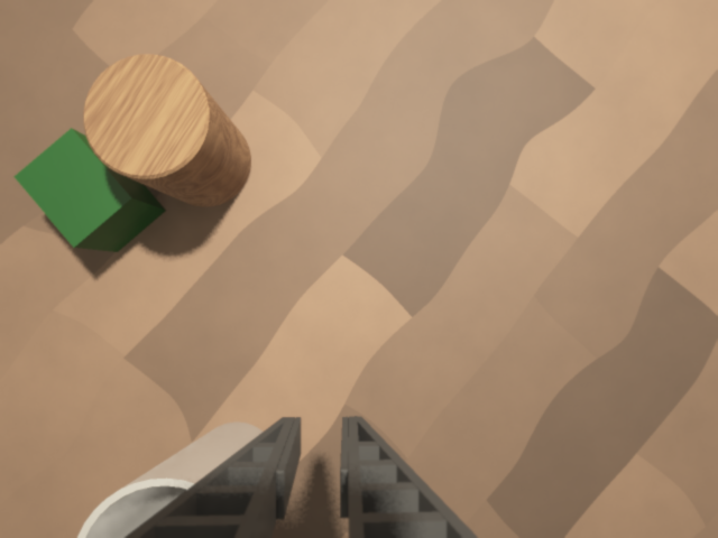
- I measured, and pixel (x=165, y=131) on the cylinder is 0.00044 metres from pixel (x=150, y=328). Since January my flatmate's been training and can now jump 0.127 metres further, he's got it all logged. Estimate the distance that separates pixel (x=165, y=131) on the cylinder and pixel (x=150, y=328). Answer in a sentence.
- That 0.00044 metres doesn't fit this picture. I'd estimate 0.133 metres.
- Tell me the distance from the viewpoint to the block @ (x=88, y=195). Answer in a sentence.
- It's roughly 0.216 metres from the lens.
